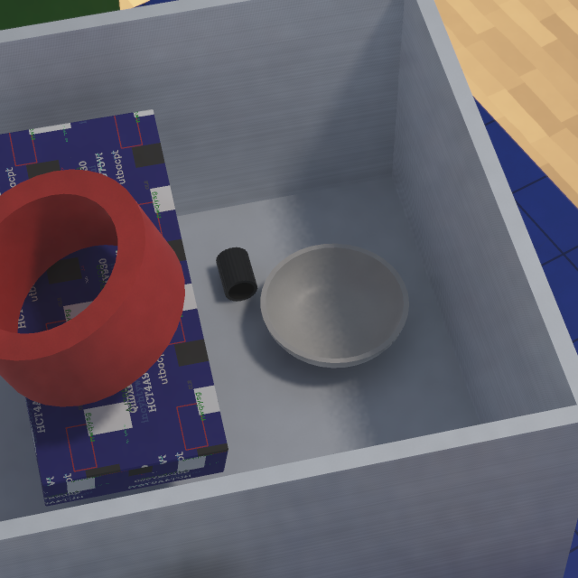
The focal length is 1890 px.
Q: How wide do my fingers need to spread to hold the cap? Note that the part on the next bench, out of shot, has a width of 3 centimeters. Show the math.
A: Depth: about 107.7 cm
Edges: (220, 279), (252, 269)
Size in the image = sqrt((252 - 220)^2 + (279 - 269)^2) = 34 px
Actual size = depth * size in the image / focal length = 107.7 * 34 / 1890 = 1.9 cm
